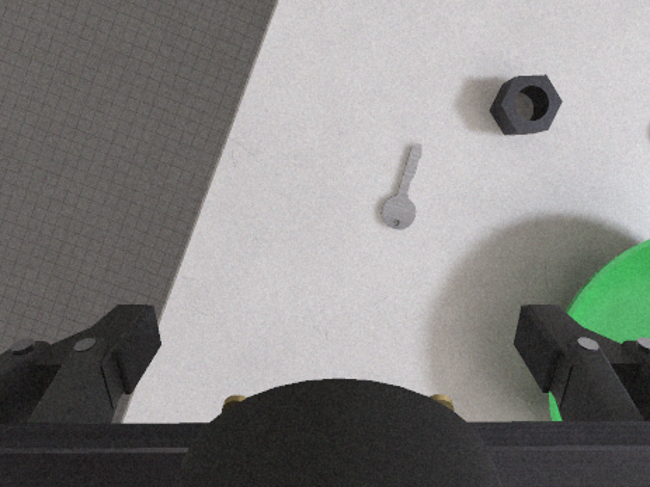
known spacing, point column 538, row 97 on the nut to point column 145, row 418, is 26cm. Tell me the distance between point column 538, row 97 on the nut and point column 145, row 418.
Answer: 26cm
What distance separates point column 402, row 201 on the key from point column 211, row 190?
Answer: 9.7cm
